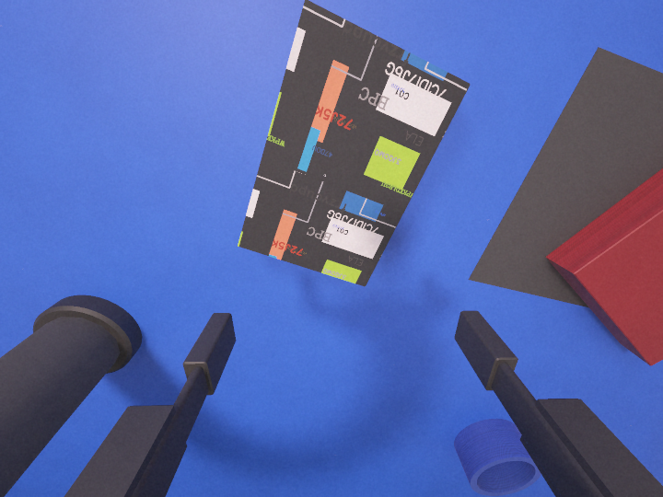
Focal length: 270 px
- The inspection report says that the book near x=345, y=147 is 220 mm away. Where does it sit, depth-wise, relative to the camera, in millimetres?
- 220 mm
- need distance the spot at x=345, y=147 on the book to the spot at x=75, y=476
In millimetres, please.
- about 670 mm
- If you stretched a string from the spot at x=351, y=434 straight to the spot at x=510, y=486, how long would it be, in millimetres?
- about 257 mm
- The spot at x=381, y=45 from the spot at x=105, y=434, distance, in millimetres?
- about 603 mm
